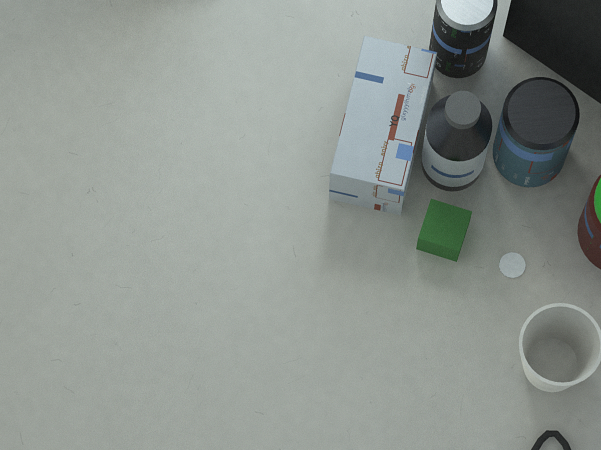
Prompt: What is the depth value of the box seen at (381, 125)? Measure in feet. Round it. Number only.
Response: 7

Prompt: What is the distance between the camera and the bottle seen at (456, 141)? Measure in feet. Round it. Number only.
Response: 6

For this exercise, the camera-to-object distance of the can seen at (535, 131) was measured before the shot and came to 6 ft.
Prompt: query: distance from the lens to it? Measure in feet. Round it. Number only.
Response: 6

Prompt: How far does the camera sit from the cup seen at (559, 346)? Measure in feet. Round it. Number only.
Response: 6

